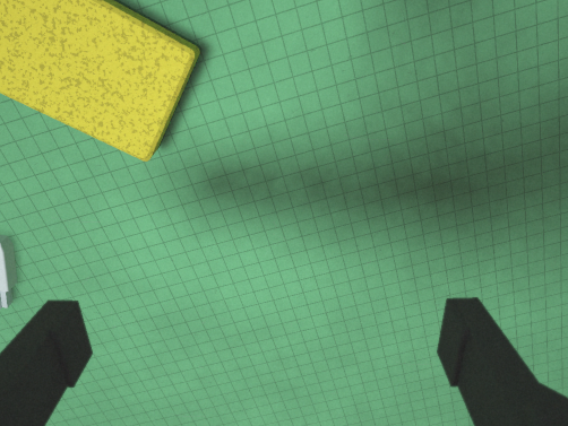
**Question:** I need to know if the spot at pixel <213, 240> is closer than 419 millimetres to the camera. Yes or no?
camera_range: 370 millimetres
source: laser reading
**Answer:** yes

